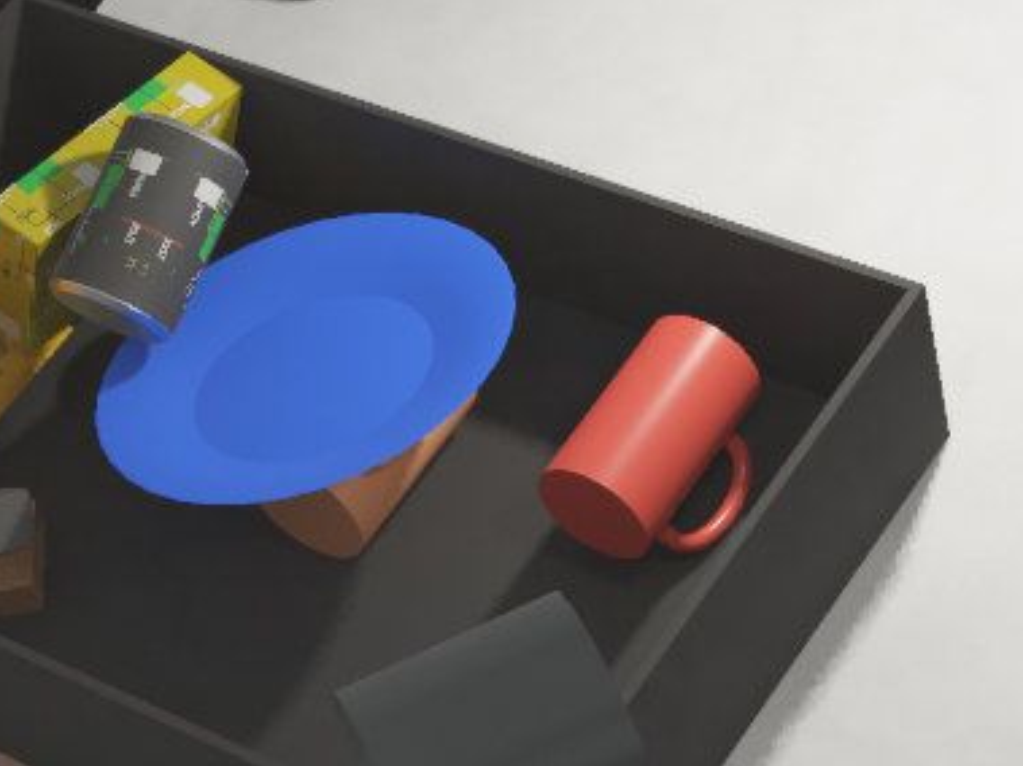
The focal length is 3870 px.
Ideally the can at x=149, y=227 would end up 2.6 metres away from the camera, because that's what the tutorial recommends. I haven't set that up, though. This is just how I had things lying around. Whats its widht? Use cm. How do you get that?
Distance from the camera ≈ 210.7 cm
Opposite edges: (90, 199), (210, 255)
Size in the image = sqrt((210 - 90)^2 + (255 - 199)^2) = 132 px
Physical size = distance from the camera * size in the image / focal length = 210.7 * 132 / 3870 = 7.2 cm
